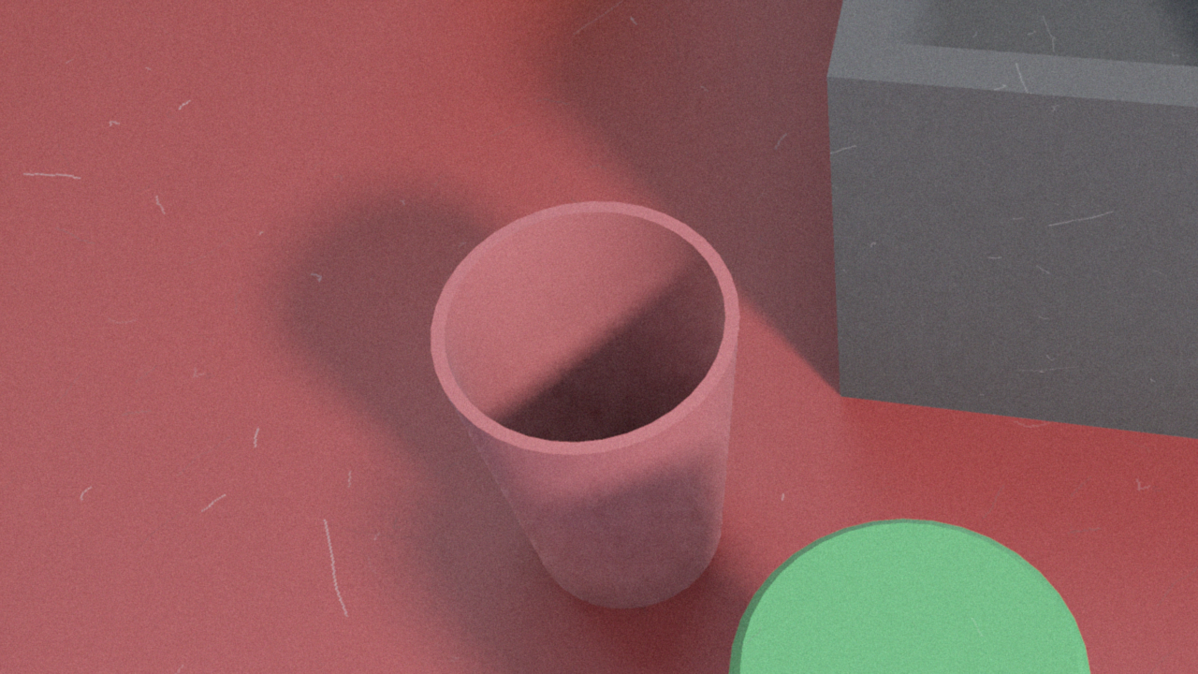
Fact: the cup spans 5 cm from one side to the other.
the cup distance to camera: 39 cm
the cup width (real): 5 cm
